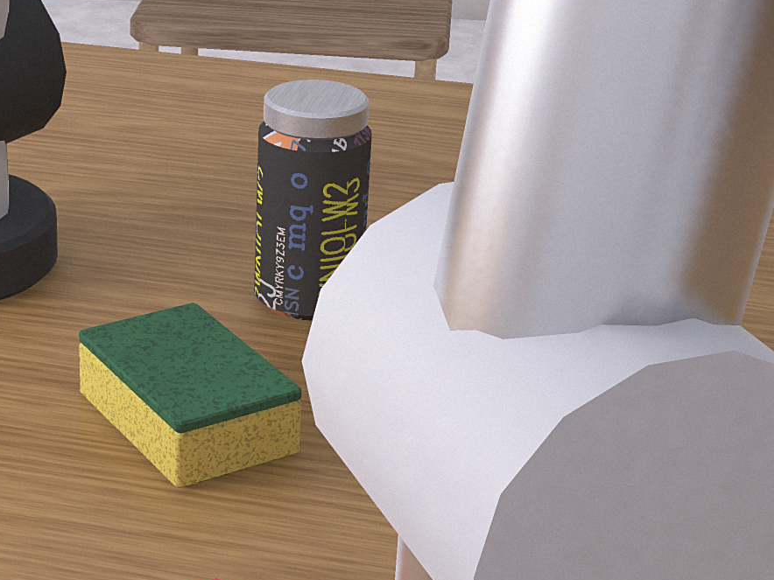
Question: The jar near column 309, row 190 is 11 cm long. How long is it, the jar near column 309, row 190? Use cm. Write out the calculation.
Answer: Actual size = 11.0 cm (given)
There's nothing to calculate: the length is 11.0 cm.
